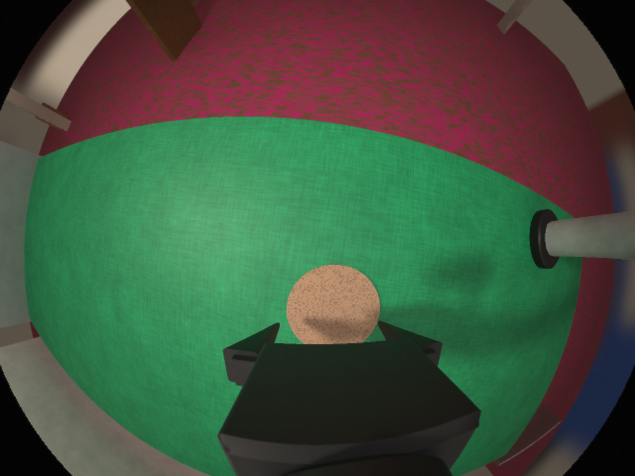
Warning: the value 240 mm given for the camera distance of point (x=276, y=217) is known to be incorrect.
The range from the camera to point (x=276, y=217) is 199 mm.
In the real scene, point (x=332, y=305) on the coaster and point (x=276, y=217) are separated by 99 mm, point to point.
